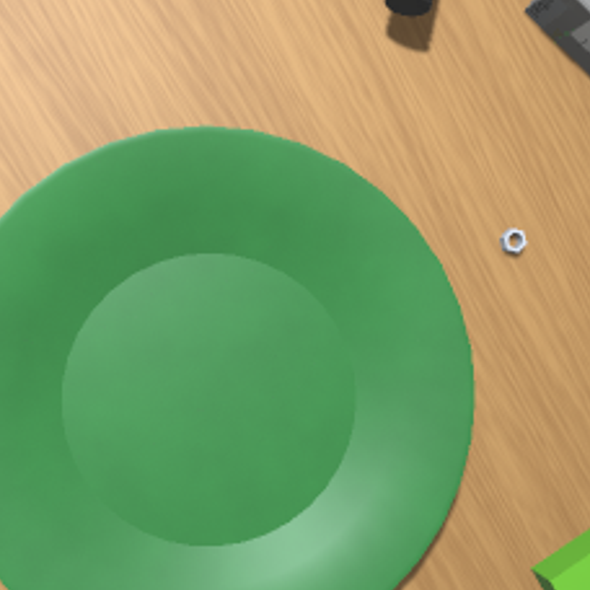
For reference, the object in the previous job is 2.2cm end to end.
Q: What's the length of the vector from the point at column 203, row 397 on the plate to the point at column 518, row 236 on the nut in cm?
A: 16cm
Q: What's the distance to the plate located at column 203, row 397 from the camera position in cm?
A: 31.3cm
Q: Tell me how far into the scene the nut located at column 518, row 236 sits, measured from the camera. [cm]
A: 34.5cm
